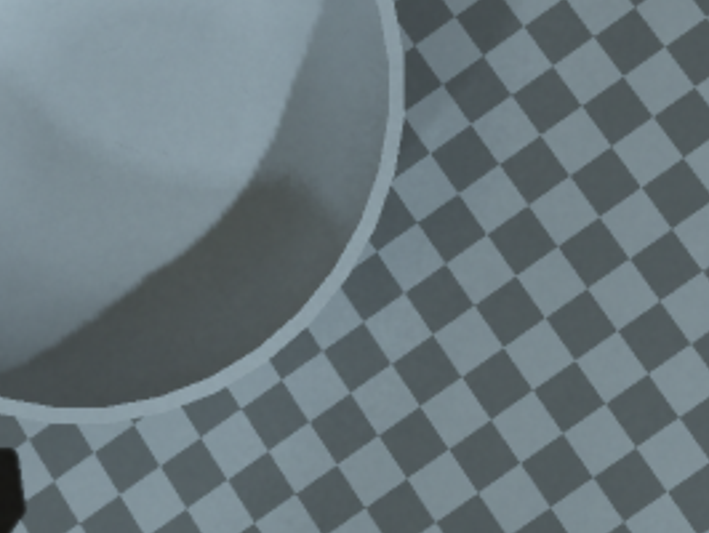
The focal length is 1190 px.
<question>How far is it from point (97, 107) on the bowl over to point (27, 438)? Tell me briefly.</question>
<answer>About 7.3 cm apart.</answer>
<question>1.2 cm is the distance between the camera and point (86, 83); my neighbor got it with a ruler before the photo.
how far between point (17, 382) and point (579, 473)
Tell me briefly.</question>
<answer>I'd say 11.3 cm.</answer>
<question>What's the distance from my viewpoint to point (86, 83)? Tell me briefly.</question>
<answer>1.2 cm can't be right. It looks like about 26.6 cm.</answer>
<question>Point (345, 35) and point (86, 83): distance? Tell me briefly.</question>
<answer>6.1 cm or so.</answer>
